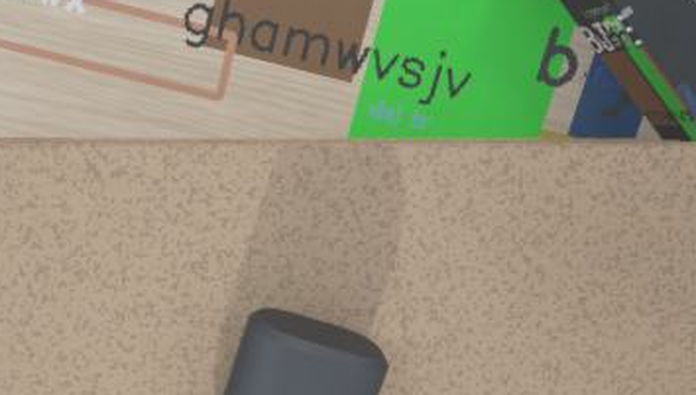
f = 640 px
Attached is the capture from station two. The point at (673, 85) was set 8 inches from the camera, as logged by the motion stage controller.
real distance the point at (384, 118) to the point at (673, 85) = 3 inches
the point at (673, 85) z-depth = 8 inches
